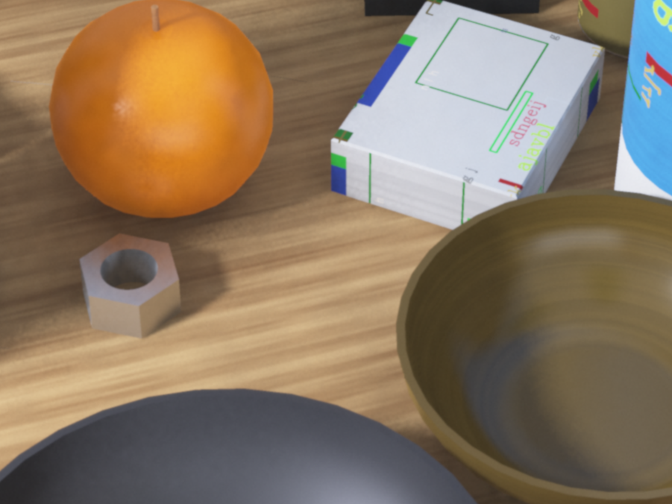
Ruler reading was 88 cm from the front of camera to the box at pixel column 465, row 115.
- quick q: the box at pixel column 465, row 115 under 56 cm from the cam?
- No
